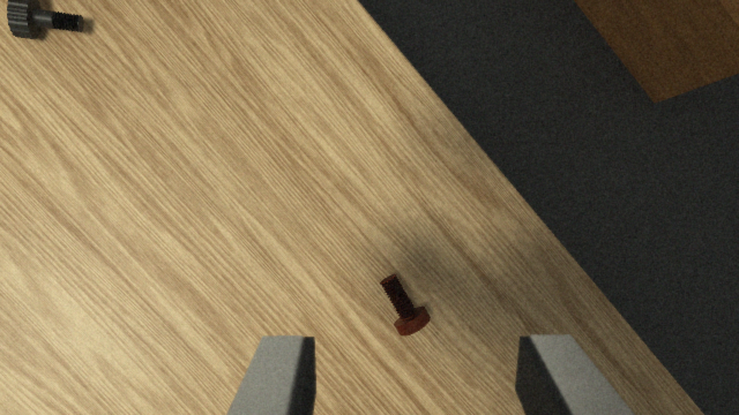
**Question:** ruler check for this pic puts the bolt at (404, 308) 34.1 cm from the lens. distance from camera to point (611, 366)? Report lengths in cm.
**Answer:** About 39.2 cm

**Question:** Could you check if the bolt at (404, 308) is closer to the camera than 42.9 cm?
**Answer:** Yes

